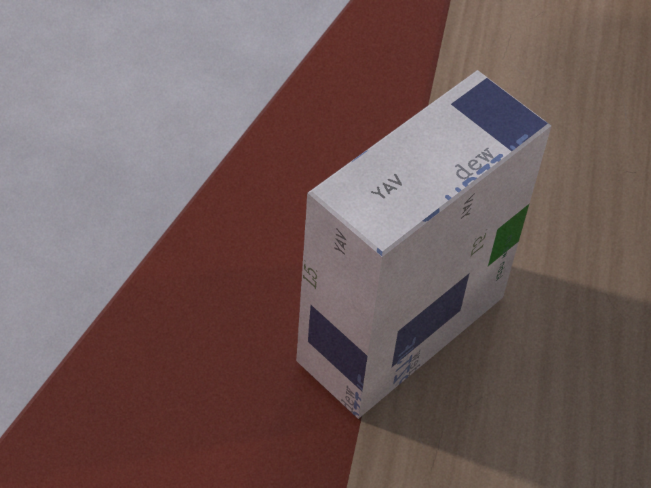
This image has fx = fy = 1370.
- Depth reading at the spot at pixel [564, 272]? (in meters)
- About 0.441m.
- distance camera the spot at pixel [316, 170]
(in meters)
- About 0.463m.
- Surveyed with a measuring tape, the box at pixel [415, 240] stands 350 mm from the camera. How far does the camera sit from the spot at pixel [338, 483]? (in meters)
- About 0.399m.
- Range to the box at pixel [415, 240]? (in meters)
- 0.35m.
